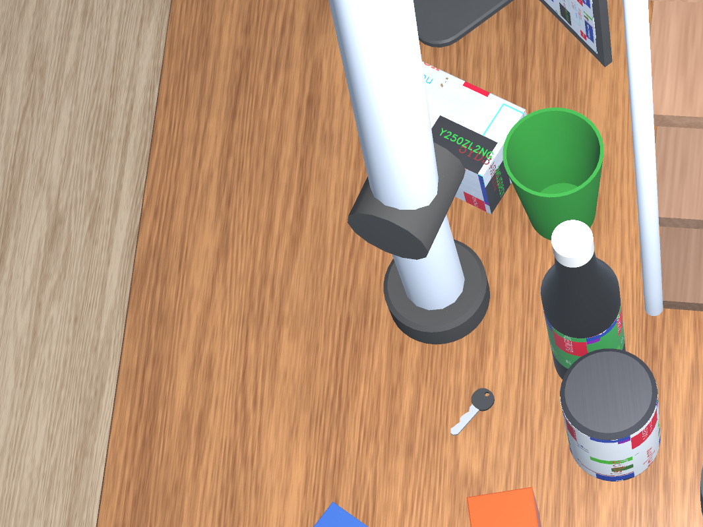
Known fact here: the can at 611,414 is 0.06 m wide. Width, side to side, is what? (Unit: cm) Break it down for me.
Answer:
Physical span = 6.0 cm (given)
So the width is 6.0 cm.
